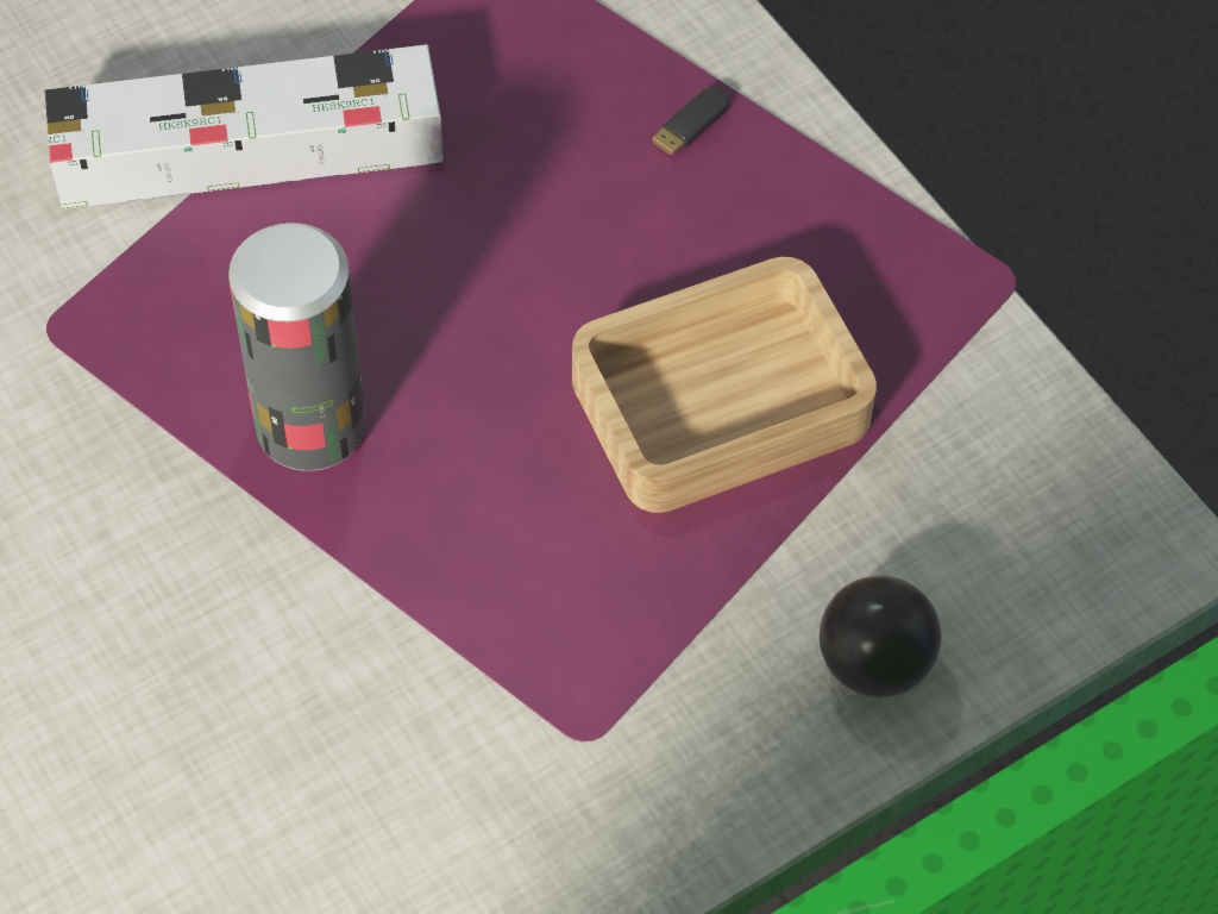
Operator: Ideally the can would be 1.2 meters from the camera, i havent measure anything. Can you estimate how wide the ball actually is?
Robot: Around 0.05 meters, I'd say.
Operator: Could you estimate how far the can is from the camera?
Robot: Looks like 1.21 meters.
